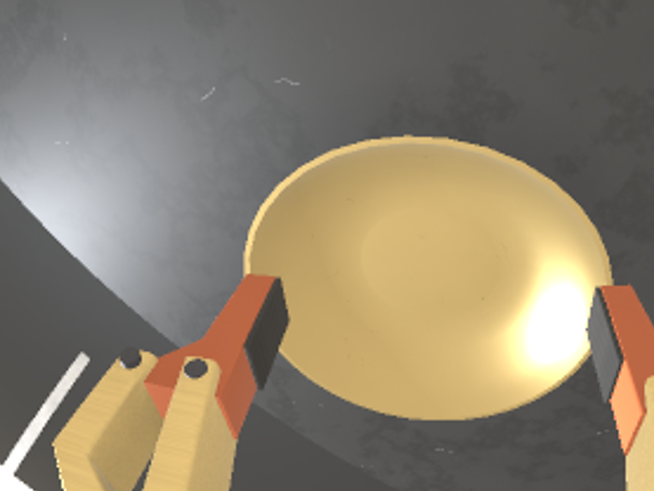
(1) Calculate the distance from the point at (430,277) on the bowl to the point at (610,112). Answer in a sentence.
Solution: It comes to 5.3 in.
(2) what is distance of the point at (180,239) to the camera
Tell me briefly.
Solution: Close to 13.1 in.
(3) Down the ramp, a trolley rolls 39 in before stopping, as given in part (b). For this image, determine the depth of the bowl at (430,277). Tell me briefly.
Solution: Maybe 11.5 in.
